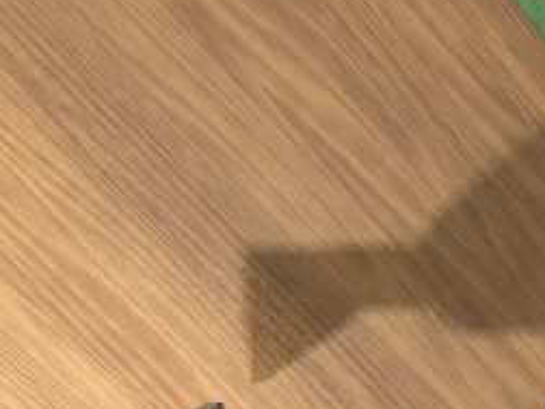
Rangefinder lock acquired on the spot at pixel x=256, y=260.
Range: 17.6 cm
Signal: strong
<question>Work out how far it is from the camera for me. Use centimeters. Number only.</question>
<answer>17.6</answer>
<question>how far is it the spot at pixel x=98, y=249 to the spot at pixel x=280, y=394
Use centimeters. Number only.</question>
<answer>8.4</answer>
